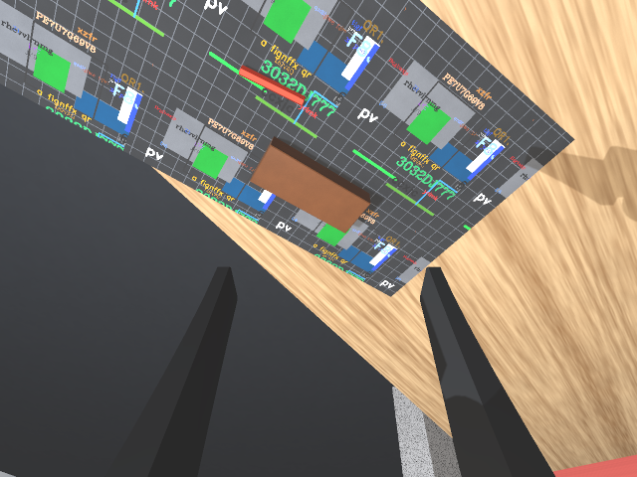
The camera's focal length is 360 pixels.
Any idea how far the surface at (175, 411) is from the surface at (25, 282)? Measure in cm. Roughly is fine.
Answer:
About 222 cm.
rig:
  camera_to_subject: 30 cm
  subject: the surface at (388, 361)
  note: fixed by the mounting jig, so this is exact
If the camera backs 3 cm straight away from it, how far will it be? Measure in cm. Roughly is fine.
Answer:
33 cm.
